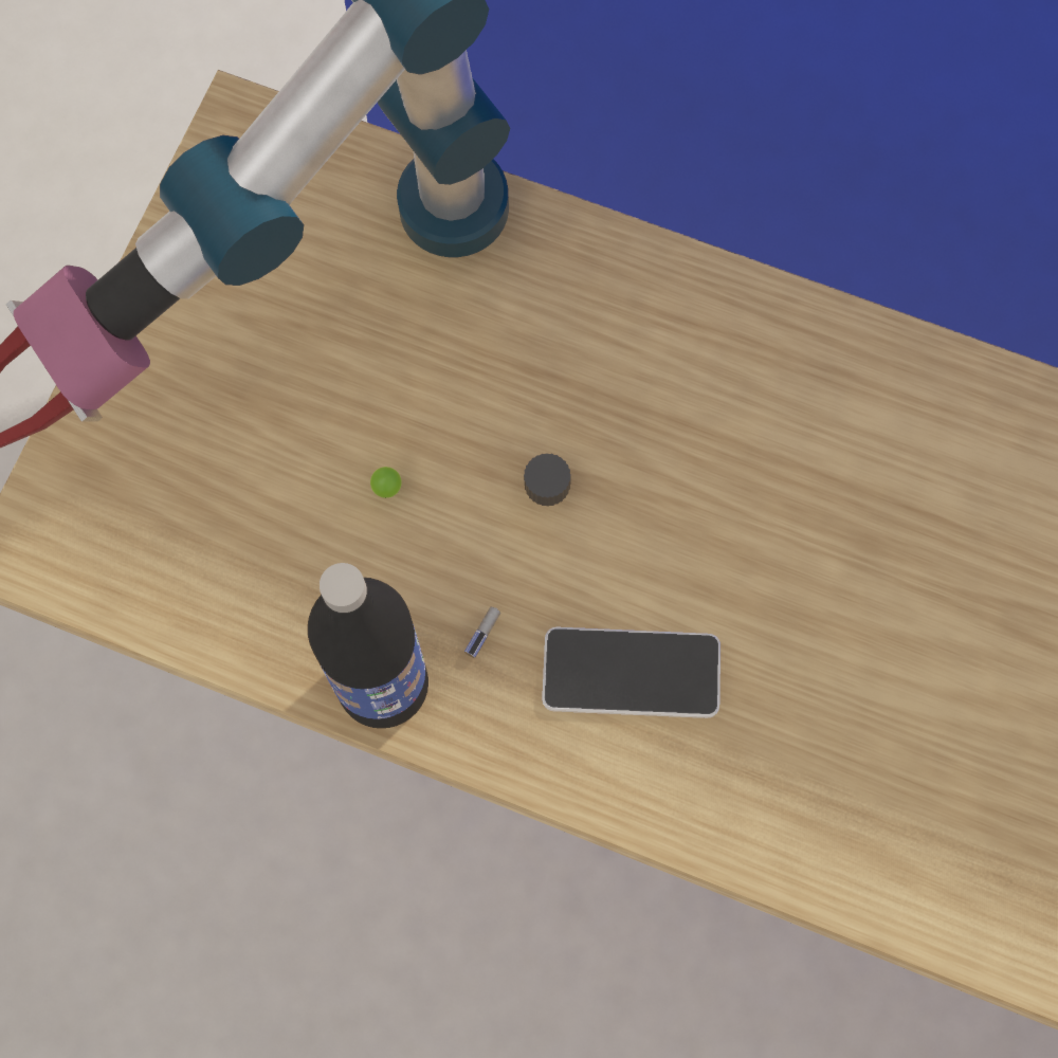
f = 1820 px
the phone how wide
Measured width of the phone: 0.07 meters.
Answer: 0.07 meters.
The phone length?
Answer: Approximately 0.14 meters.
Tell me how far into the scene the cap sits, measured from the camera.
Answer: Approximately 1.54 meters.
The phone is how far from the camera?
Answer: Approximately 1.5 meters.
